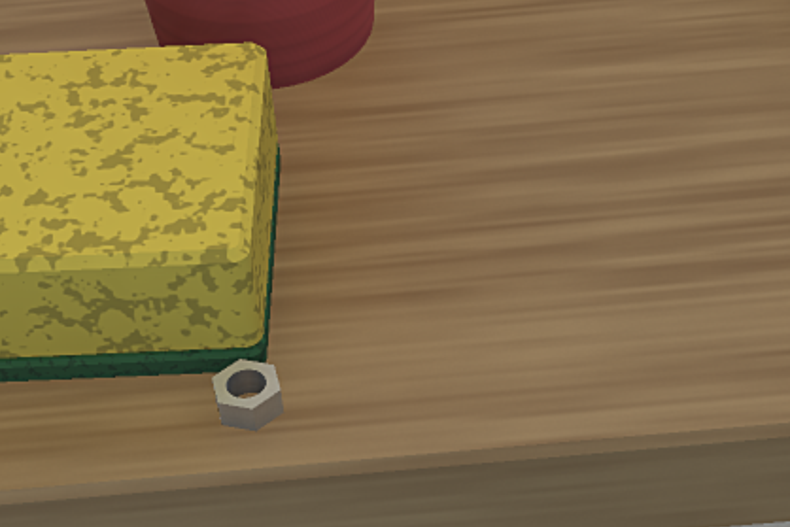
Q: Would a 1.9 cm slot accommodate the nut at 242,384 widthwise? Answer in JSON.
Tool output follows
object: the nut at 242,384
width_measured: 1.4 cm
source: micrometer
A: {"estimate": true}
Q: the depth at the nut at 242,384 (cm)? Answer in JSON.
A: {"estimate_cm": 46.6}
